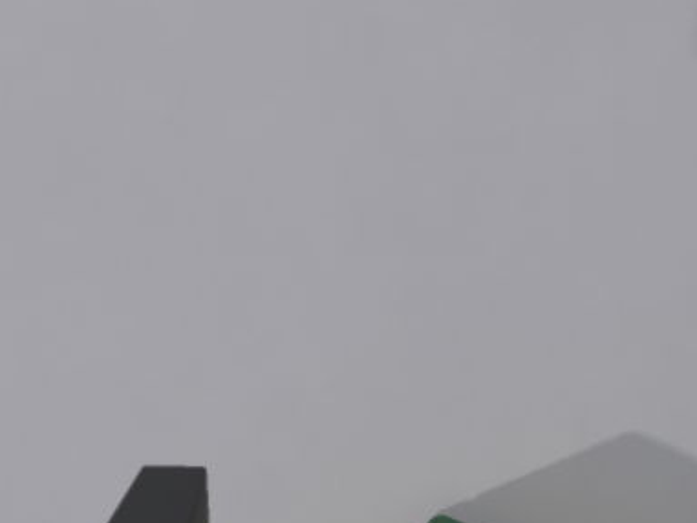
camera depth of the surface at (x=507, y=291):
186 mm.
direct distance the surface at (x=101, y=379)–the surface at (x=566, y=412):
88 mm.
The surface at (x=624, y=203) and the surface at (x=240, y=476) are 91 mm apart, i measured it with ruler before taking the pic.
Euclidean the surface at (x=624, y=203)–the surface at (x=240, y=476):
91 mm.
